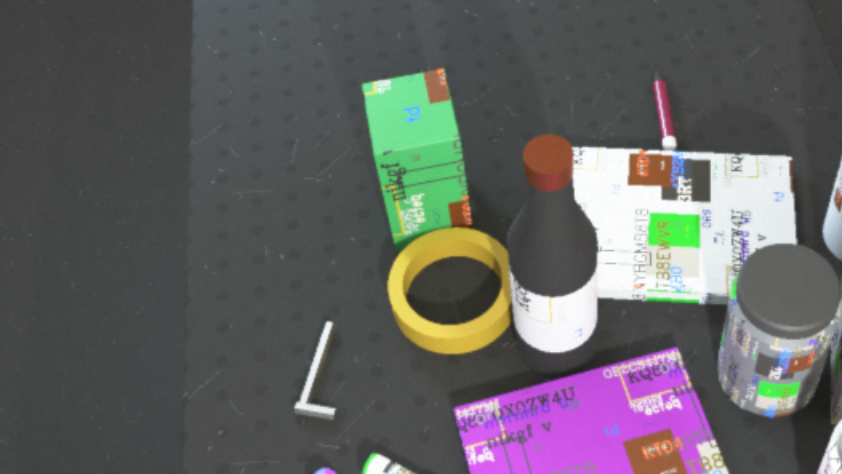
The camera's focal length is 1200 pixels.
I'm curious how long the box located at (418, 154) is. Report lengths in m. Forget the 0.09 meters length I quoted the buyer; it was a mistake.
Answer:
close to 0.125 meters
